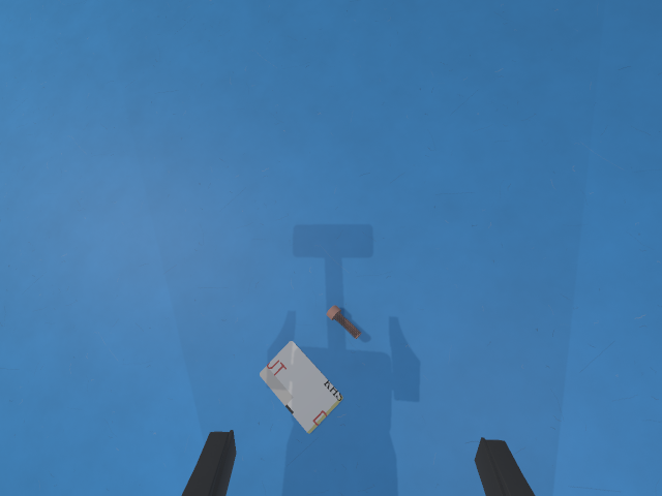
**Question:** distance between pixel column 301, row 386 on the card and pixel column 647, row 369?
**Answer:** 337 millimeters

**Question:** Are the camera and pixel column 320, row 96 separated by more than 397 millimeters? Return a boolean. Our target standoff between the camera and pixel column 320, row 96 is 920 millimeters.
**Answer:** true

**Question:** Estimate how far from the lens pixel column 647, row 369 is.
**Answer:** 368 millimeters

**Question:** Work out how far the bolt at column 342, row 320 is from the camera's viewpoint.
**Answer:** 430 millimeters

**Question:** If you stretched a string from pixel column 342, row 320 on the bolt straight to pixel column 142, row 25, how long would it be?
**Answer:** 568 millimeters

